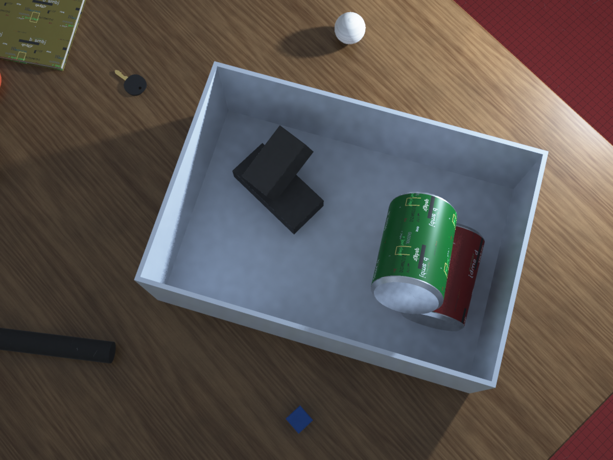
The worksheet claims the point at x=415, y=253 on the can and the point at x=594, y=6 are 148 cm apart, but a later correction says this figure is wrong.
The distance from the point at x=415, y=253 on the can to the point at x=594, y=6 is 160 cm.
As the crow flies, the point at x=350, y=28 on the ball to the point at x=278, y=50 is 10 cm.
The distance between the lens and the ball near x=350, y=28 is 91 cm.
